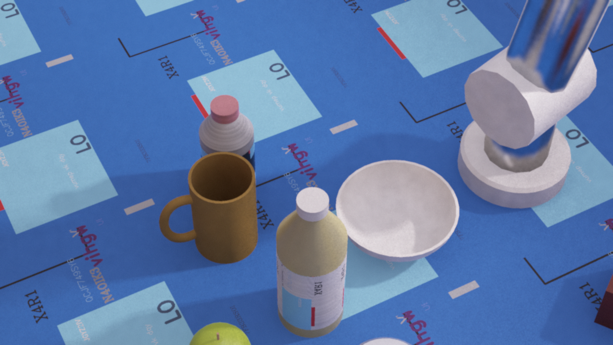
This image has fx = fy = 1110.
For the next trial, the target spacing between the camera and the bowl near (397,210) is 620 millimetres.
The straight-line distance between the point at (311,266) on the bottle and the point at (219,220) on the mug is 140 millimetres.
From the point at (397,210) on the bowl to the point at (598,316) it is 245 millimetres.
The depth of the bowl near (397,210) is 1240 millimetres.
